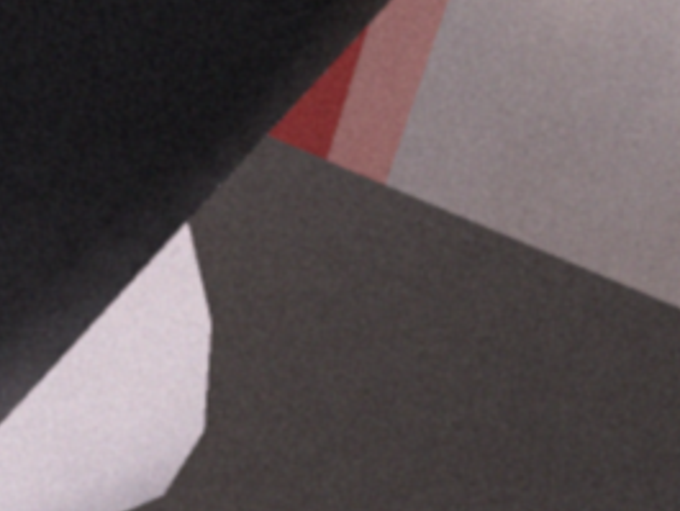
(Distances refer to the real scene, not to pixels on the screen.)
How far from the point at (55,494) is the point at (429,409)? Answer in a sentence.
I get 0.196 meters.

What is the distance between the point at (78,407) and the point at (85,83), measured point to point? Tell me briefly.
About 0.137 meters.

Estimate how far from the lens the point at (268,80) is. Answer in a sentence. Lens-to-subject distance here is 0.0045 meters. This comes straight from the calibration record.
Roughly 0.27 meters. The 0.0045 meters figure must have the wrong number or unit.

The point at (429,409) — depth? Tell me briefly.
Somewhere near 0.578 meters.

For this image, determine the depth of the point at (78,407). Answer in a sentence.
It's about 0.39 meters away.

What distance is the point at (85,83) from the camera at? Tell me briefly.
0.261 meters.

